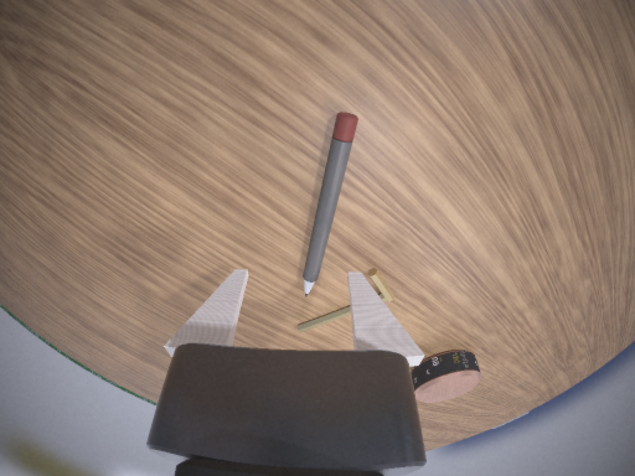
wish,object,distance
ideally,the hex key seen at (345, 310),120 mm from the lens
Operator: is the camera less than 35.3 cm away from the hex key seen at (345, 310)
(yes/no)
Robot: yes
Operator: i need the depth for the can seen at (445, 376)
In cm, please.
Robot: 25.4
